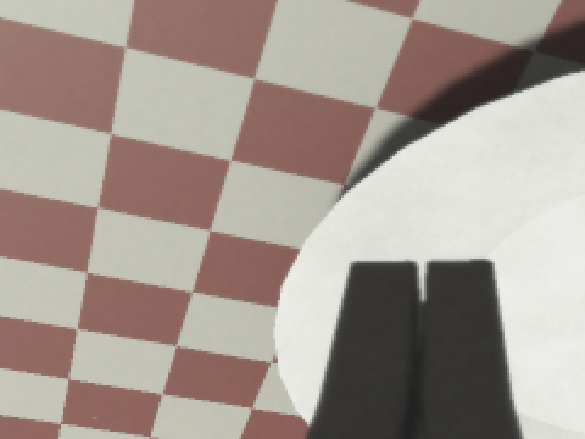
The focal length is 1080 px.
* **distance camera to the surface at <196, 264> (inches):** 12
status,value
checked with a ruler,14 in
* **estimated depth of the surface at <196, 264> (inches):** 14
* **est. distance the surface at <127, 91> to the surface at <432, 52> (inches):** 3
